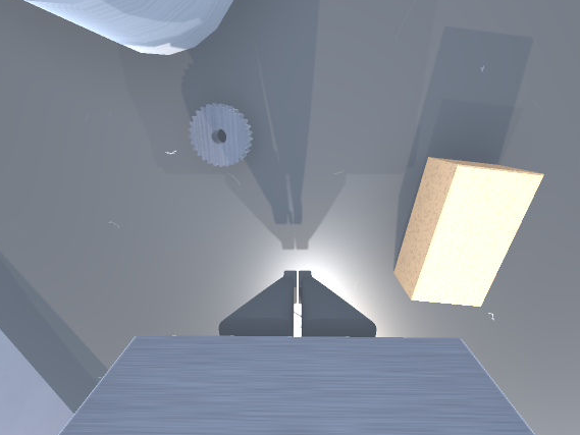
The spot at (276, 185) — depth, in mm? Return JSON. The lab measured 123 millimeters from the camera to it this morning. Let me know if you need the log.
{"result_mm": 123}
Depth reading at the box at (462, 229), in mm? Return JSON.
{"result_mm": 102}
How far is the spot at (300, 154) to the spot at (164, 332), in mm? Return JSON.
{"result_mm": 141}
